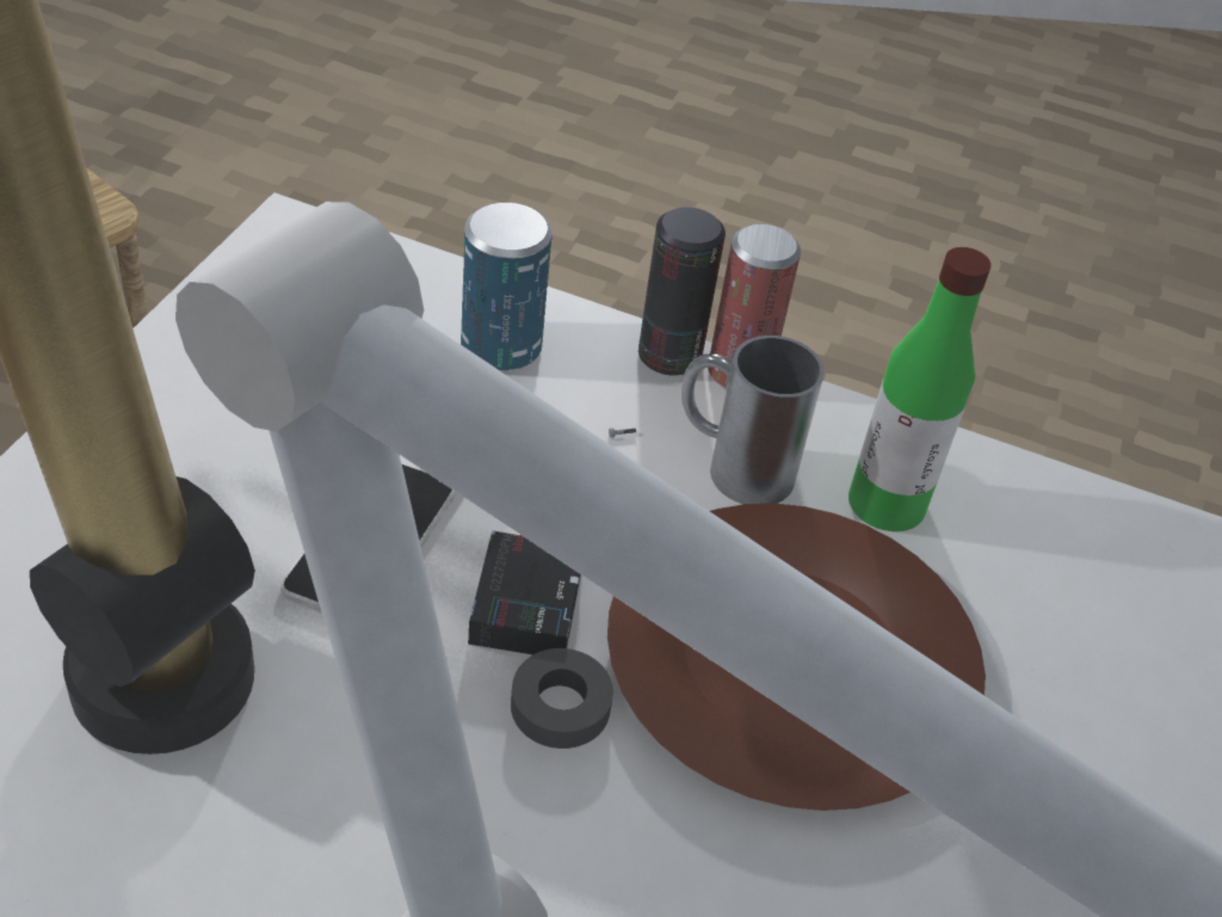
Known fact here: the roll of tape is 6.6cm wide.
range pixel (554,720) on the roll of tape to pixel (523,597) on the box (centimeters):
9.7
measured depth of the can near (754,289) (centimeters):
114.6
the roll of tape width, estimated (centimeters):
6.6
